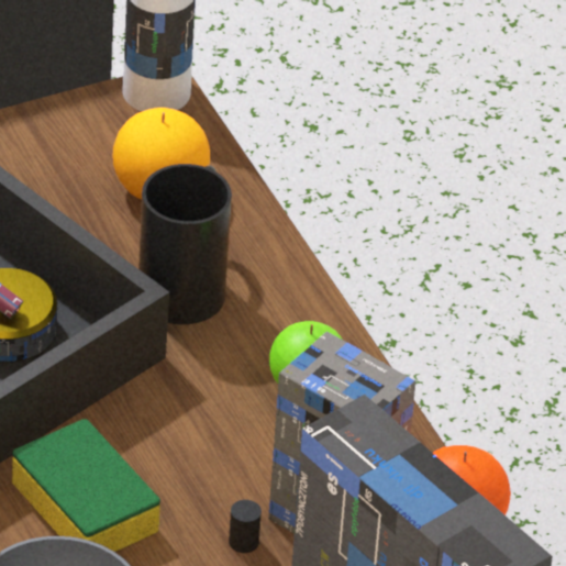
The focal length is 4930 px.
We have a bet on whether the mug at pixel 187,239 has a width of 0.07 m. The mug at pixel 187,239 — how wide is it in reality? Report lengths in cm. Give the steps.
Depth ≈ 408.9 cm
Edges: (140, 241), (228, 246)
Size in pixels = √((228 − 140)² + (246 − 241)²) = 88 px
Physical size = depth × size in pixels ÷ focal length = 408.9 × 88 ÷ 4930 = 7.3 cm
